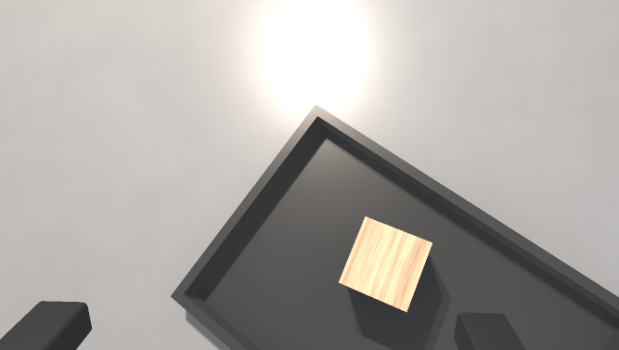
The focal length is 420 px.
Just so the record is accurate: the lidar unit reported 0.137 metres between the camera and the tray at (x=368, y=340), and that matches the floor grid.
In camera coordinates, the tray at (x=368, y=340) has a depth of 0.137 metres.
